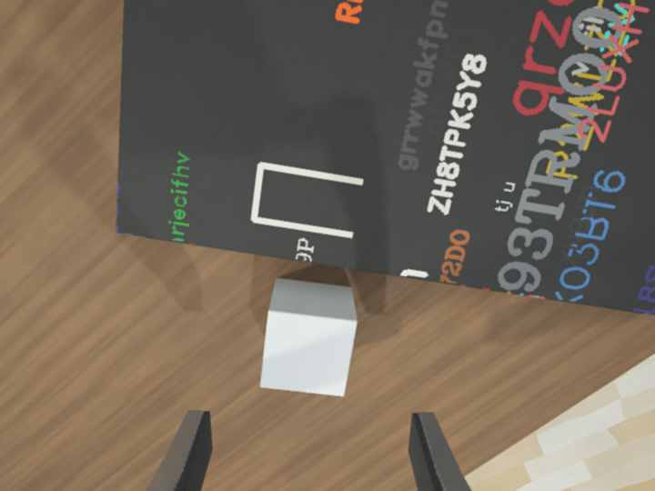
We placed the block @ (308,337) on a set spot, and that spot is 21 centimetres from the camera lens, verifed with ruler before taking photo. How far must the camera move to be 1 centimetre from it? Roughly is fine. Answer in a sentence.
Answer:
That comes to 20 centimetres.
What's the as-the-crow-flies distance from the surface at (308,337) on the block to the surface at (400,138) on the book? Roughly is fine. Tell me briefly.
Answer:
10 centimetres
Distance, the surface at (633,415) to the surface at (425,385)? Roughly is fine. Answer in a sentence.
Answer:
I get 13 centimetres.
